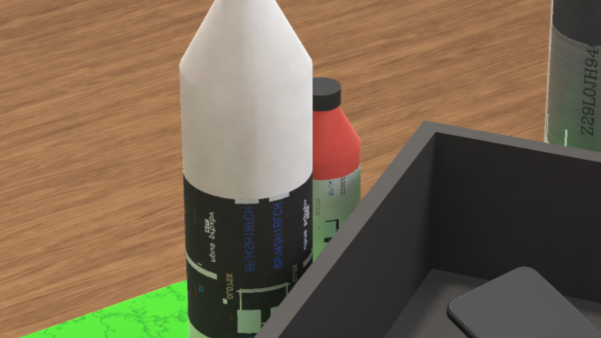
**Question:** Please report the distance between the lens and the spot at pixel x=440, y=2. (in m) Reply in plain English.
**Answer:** 3.62 m, roughly.

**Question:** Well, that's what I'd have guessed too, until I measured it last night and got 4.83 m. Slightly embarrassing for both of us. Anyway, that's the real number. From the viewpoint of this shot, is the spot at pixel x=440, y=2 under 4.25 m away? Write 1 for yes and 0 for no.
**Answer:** 0

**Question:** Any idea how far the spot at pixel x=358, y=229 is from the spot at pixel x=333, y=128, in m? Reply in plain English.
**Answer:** 0.18 m

